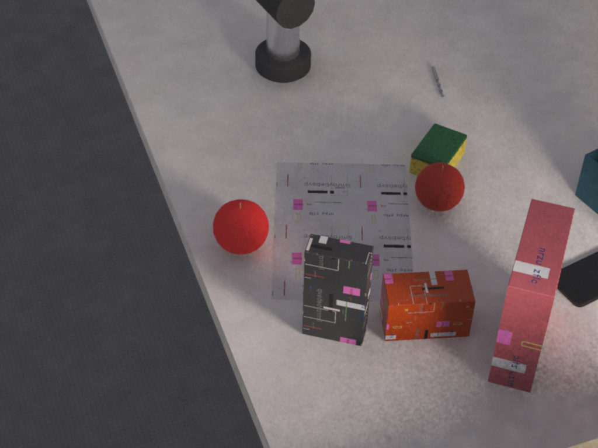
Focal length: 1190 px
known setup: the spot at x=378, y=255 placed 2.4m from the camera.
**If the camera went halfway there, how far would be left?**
1.2m.

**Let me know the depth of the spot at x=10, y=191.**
3.79m.

